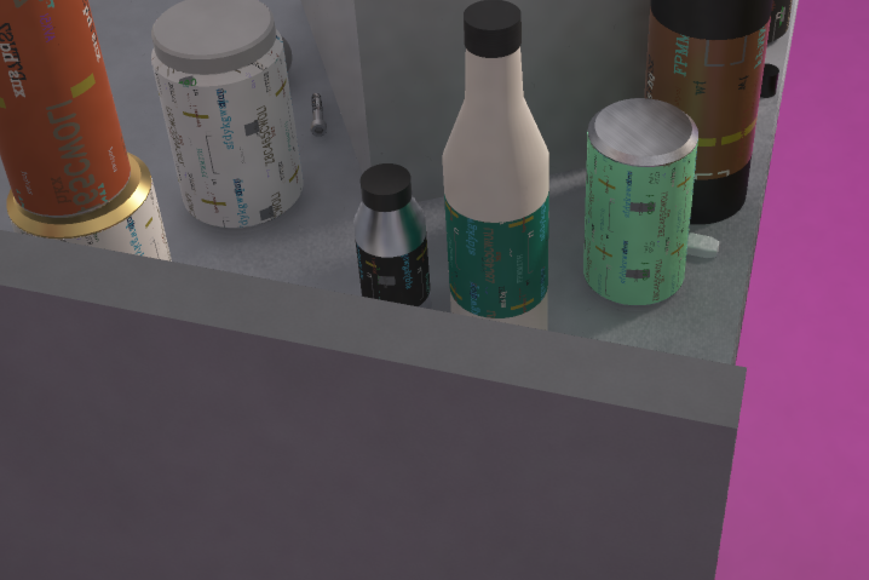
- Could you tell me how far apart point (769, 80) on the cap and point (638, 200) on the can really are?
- 27.2 cm
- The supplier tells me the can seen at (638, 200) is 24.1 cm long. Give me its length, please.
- 24.1 cm
